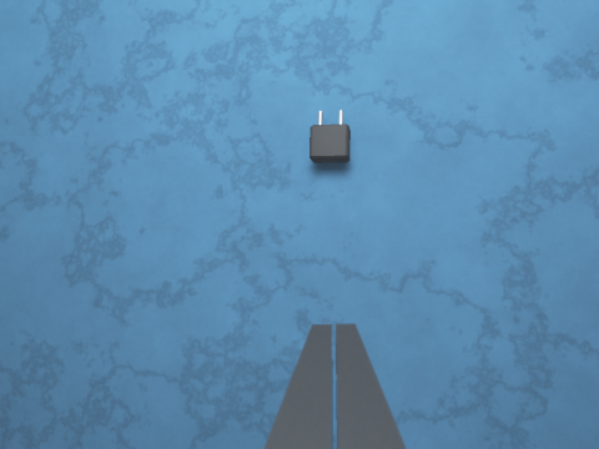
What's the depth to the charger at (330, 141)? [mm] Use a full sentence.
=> The distance between the lens and the charger at (330, 141) is 349 mm.
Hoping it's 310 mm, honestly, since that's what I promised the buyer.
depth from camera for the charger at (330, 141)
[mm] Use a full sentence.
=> The range from the camera to the charger at (330, 141) is 349 mm.
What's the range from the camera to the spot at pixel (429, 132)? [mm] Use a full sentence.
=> The spot at pixel (429, 132) is at a depth of 349 mm.
